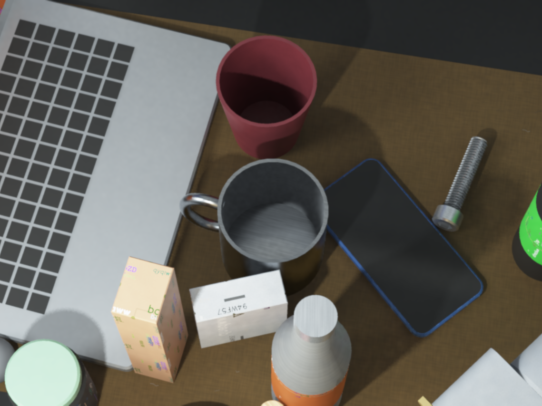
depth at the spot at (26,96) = 123.7 cm
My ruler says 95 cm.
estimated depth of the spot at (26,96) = 95 cm
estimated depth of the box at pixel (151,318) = 75.2 cm
